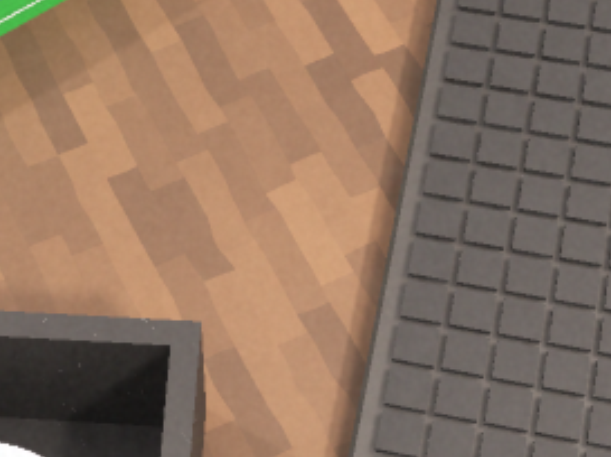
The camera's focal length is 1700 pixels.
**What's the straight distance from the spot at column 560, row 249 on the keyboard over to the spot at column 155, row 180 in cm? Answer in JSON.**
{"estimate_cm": 16.8}

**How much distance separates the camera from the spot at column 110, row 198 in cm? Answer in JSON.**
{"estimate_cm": 70.6}

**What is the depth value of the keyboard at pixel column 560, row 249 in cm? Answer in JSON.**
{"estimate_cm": 68.4}

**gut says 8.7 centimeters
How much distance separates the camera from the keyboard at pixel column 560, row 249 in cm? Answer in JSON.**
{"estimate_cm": 68.4}

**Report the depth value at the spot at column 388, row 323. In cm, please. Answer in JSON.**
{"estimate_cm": 66.5}

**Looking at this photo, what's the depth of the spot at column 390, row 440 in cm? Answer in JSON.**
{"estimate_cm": 63.7}

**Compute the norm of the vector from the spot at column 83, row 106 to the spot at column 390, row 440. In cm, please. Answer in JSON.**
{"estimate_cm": 20.5}

